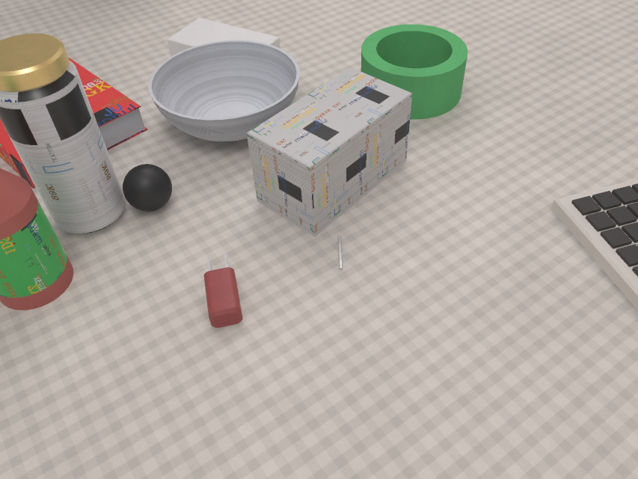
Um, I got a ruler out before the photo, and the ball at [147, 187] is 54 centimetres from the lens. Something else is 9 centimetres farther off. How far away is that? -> 63 centimetres
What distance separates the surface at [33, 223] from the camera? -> about 45.3 centimetres
